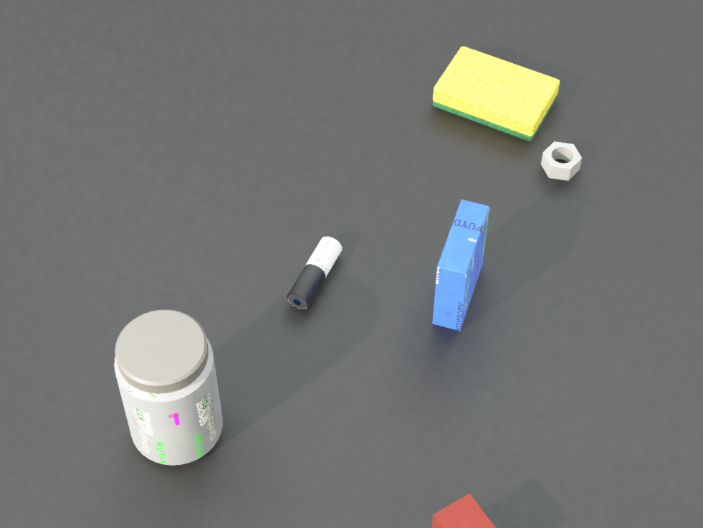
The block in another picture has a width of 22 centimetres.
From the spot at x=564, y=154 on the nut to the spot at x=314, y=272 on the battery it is 28 centimetres.
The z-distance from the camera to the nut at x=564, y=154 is 129 centimetres.
